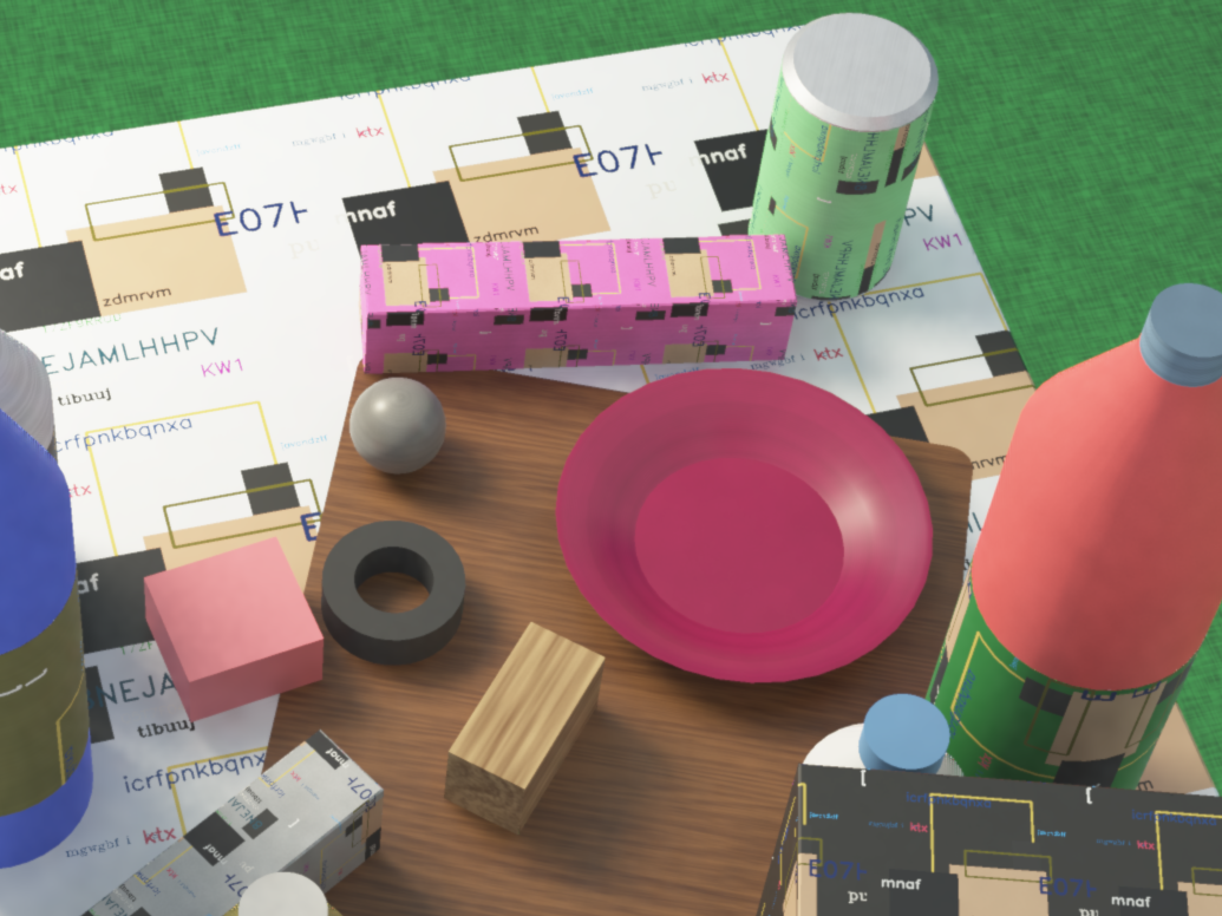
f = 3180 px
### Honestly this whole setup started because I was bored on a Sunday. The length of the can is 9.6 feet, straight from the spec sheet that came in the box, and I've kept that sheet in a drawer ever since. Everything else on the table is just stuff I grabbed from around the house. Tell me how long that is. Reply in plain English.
It looks closer to 0.4 feet, so I'd double-check that 9.6 feet.

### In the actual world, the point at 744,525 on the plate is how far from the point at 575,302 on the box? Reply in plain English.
roughly 0.4 feet

